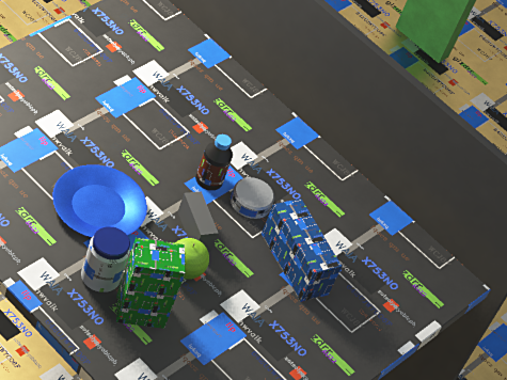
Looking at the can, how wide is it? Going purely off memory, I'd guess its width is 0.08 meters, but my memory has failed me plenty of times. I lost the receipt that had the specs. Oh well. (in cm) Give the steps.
Depth ≈ 321.6 cm
Edge pixels: (232, 189), (271, 206)
Size in pixels = sqrt((271 - 232)^2 + (206 - 189)^2) = 43 px
Focal length ≈ 1620 px
True size = depth * size in pixels / focal length = 321.6 * 43 / 1620 = 8.5 cm
